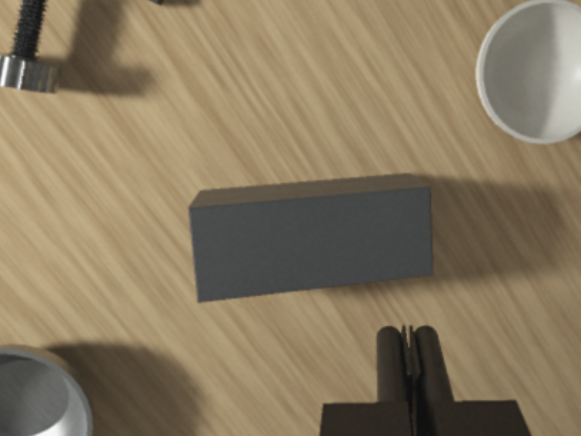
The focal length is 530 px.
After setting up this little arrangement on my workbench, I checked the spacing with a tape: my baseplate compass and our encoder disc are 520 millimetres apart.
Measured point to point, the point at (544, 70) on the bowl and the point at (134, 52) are 269 millimetres apart.
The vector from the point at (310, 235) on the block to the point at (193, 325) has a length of 117 millimetres.
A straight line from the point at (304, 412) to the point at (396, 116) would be 217 millimetres long.
